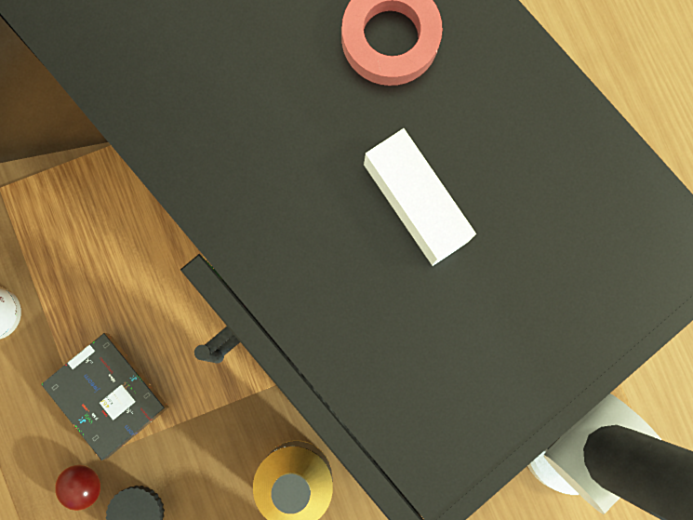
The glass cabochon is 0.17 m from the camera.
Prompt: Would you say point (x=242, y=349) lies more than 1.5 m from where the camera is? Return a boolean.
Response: false

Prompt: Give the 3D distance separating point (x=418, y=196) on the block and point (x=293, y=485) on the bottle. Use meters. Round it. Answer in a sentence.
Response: In the real scene, point (x=418, y=196) on the block and point (x=293, y=485) on the bottle are separated by 0.36 m, point to point.

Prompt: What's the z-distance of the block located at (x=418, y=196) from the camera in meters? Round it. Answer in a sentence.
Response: Relative to the camera, the block located at (x=418, y=196) sits at a depth of 0.63 m.

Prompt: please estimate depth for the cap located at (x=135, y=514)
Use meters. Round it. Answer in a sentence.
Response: The depth at the cap located at (x=135, y=514) is 1.06 m.

